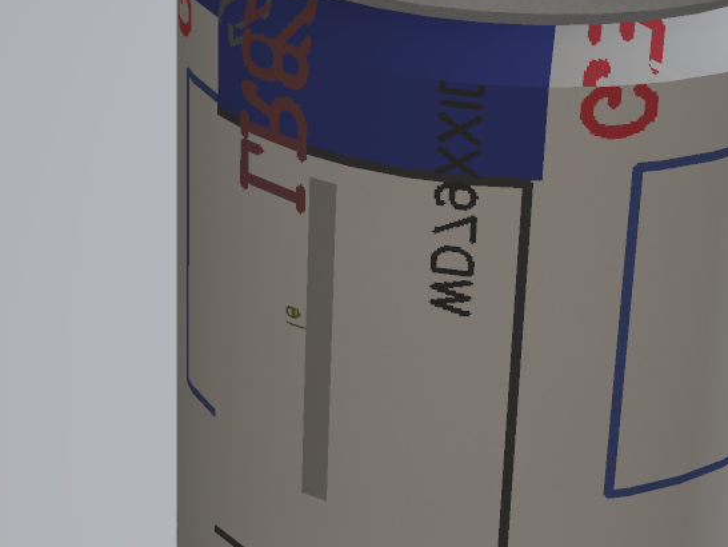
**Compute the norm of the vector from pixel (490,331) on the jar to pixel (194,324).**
about 1.7 inches

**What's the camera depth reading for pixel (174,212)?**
about 21.9 inches

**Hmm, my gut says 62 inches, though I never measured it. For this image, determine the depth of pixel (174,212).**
about 21.9 inches

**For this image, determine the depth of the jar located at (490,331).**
about 10.8 inches

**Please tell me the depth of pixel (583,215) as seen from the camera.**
about 10.6 inches

